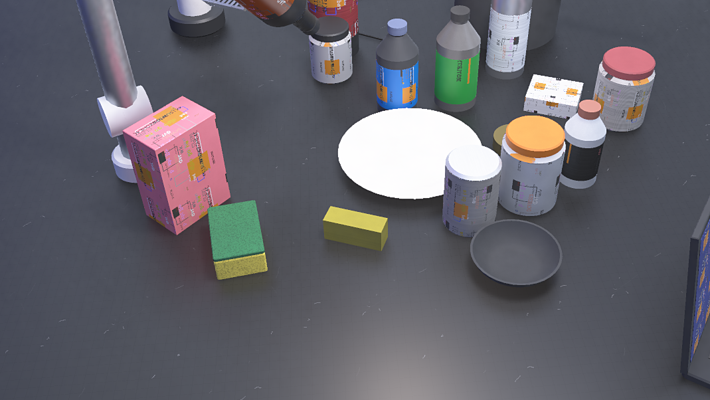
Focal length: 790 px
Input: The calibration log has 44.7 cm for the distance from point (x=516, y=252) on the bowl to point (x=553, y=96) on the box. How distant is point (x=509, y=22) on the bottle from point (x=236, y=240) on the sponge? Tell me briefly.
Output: I get 77.2 cm.
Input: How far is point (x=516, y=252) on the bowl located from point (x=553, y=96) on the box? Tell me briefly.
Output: Based on your figure, 44.7 cm.
